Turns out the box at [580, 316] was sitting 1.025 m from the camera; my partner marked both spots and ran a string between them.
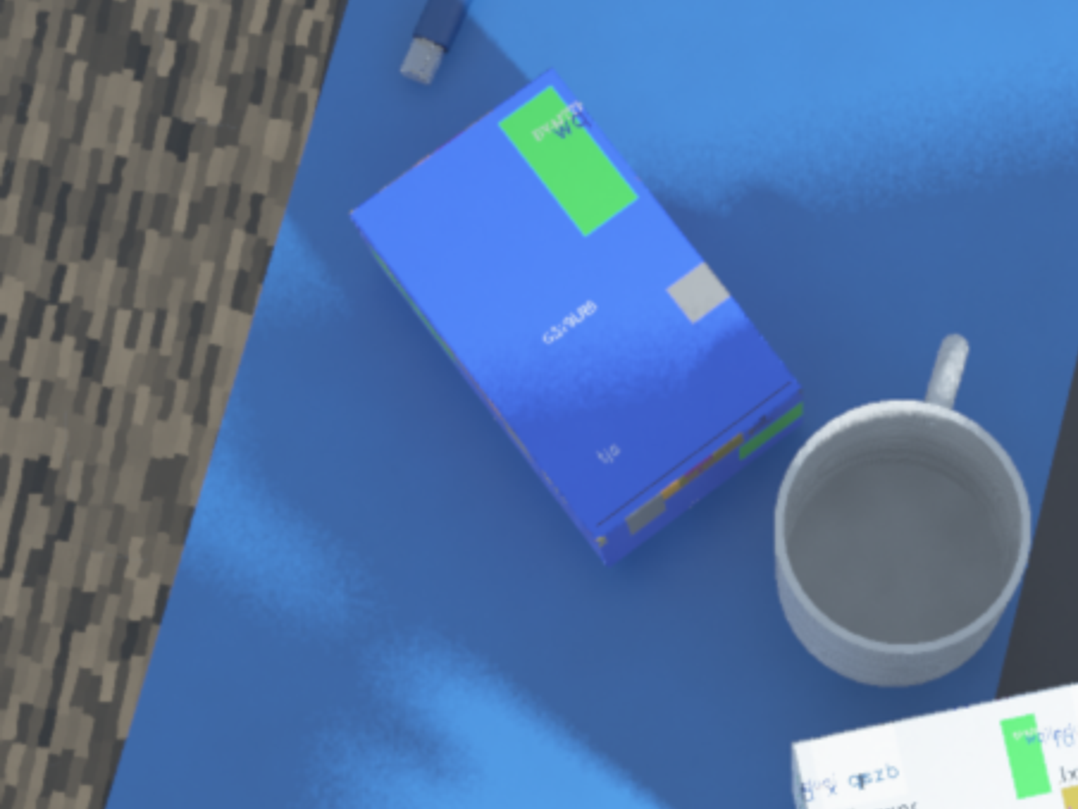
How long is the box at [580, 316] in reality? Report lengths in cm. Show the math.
Depth ≈ 102.5 cm (given)
Edge pixels: (451, 141), (713, 488)
Size in the image = sqrt((713 - 451)^2 + (488 - 141)^2) = 435 px
Focal length ≈ 2740 px
Physical size = depth * size in the image / focal length = 102.5 * 435 / 2740 = 16.3 cm
